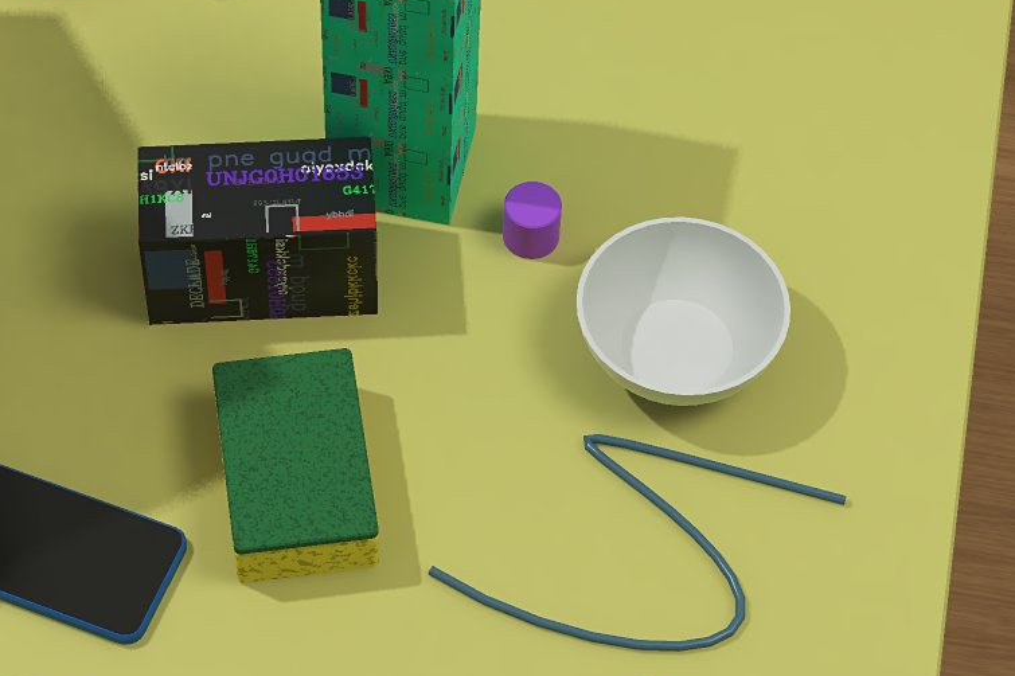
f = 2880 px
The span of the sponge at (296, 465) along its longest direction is 0.4 ft.
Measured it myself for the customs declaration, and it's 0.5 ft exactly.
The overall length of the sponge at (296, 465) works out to 0.5 ft.
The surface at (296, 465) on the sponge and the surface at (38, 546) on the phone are 0.6 ft apart.
